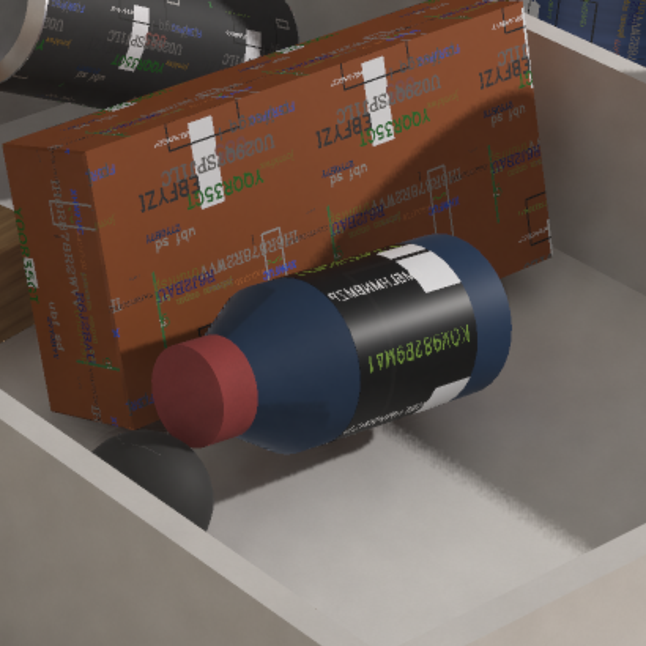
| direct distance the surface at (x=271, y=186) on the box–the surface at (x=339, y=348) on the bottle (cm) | 8.2 |
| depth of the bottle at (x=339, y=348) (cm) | 77.5 |
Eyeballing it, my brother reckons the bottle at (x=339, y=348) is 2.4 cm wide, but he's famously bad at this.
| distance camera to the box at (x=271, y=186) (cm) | 83.6 |
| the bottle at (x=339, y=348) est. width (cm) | 4.9 |
